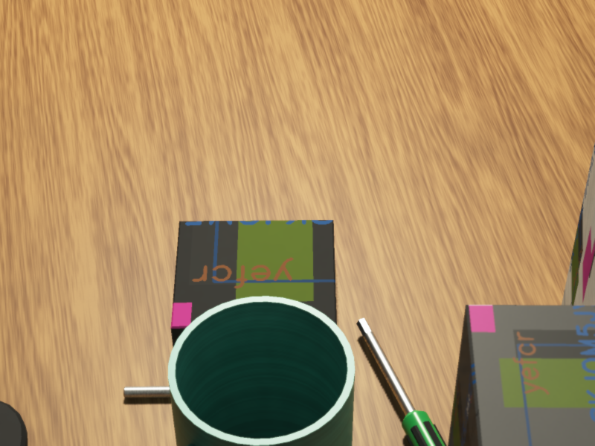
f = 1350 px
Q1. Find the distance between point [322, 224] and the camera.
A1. Point [322, 224] has a depth from the camera of 731 millimetres.

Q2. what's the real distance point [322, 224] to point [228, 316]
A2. A straight line from point [322, 224] to point [228, 316] would be 153 millimetres long.

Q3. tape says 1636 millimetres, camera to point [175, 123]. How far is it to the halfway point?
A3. That would be 818 millimetres.

